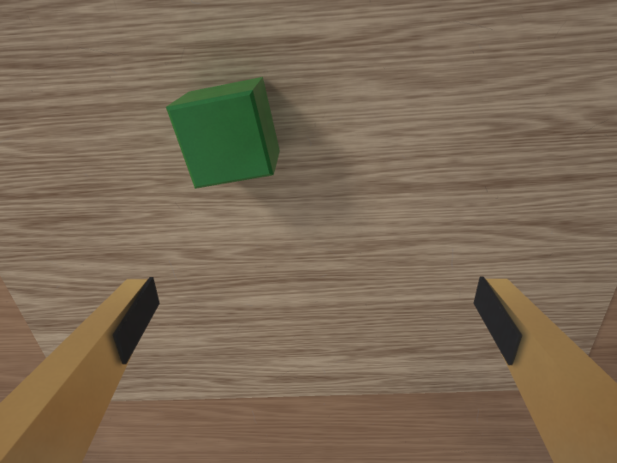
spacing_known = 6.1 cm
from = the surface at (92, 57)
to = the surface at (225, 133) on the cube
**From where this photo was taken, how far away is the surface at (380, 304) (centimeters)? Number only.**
19.2

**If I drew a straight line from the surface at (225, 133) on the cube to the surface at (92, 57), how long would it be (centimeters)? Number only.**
6.1

